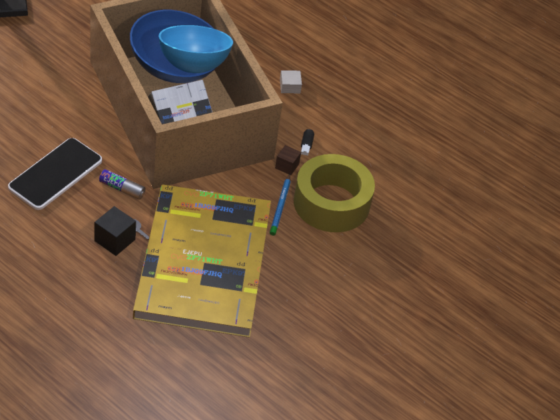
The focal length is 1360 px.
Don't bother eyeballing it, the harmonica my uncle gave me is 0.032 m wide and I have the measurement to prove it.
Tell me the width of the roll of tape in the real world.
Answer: Roughly 0.11 m.
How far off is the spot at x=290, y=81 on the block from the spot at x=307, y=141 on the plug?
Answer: Roughly 0.13 m.
